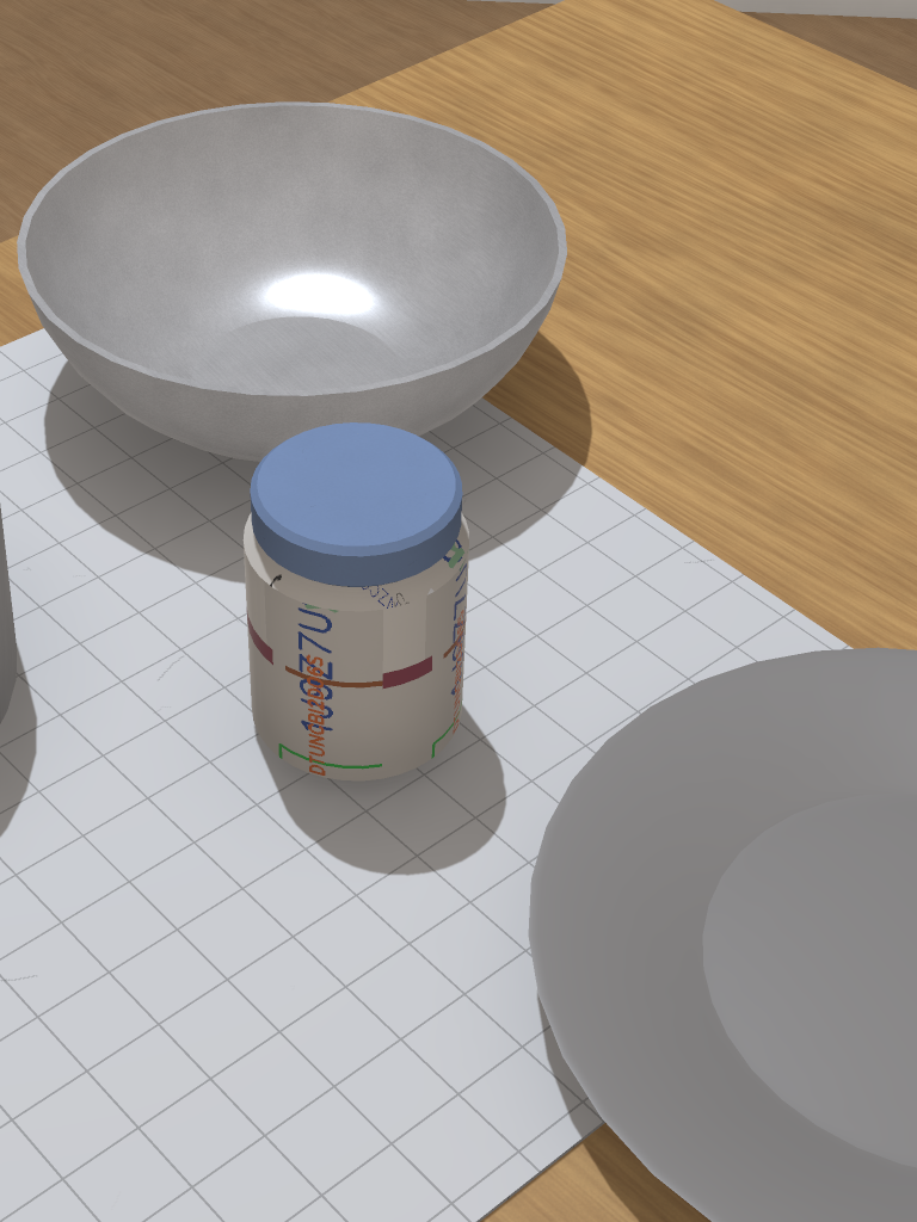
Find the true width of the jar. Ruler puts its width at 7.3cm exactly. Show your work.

True size ≈ 7.3 cm, as given
No estimate is needed, so the answer is 7.3 cm.
